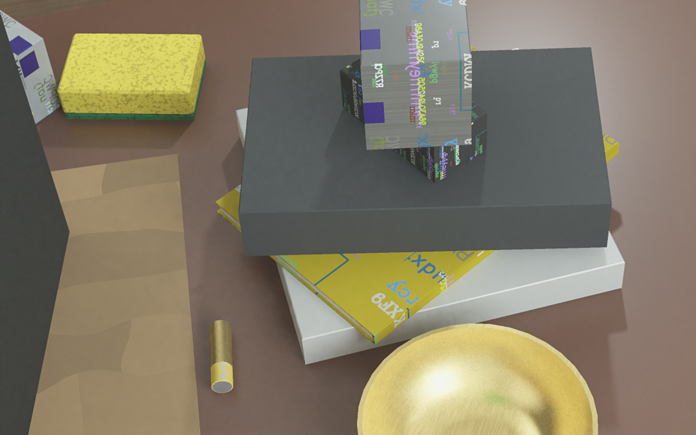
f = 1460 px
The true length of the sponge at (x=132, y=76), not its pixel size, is 108 mm.
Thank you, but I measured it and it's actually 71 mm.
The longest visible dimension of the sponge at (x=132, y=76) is 71 mm.
